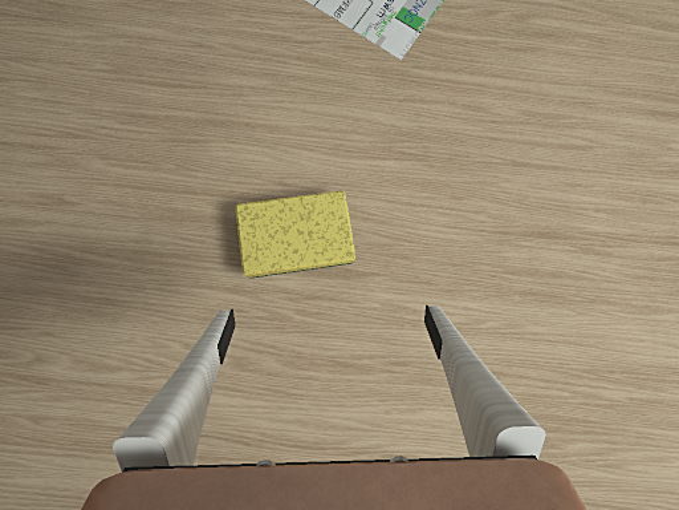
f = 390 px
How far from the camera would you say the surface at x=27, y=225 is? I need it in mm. approx. 338 millimetres
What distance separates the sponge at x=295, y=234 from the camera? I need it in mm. approx. 321 millimetres
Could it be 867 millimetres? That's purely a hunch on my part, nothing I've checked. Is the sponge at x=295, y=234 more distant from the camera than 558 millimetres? no
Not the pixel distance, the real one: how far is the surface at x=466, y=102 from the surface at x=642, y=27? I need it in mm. approx. 205 millimetres
